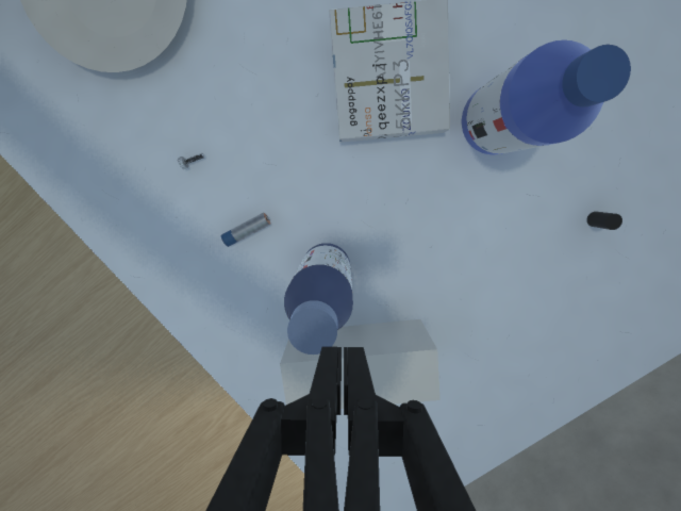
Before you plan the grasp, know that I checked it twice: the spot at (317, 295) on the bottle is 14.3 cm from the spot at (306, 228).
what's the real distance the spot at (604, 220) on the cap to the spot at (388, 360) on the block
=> 24.4 cm.
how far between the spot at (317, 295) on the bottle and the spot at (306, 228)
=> 14.3 cm.
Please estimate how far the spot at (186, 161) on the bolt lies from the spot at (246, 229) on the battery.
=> 8.7 cm.
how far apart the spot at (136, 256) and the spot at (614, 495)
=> 69.2 cm.
